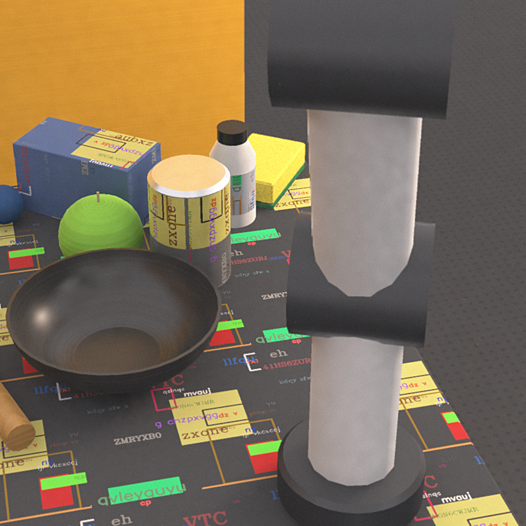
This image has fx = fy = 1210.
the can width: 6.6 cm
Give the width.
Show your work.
True size = 6.6 cm (as stated)
No estimate is needed, so the answer is 6.6 cm.
